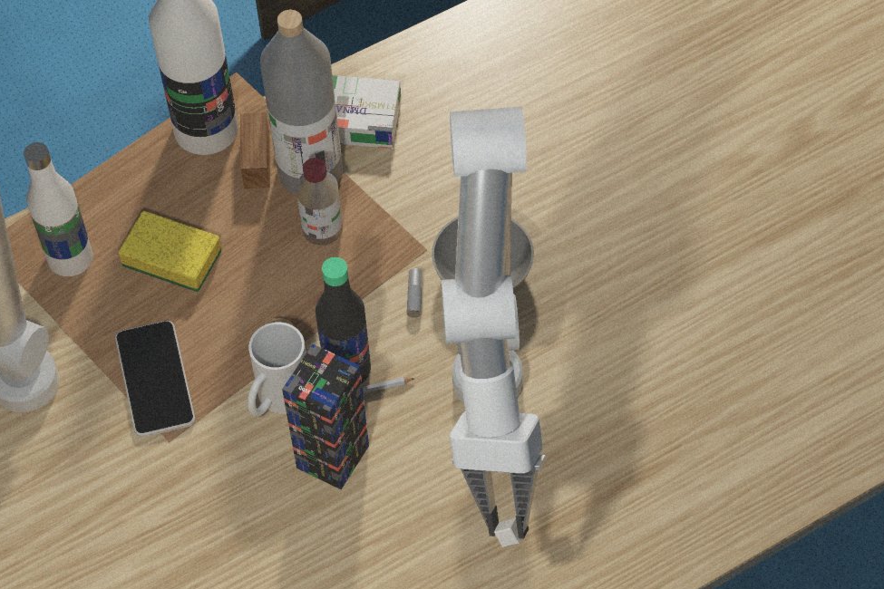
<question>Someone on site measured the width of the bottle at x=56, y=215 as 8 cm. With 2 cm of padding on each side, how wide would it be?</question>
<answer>12 cm</answer>
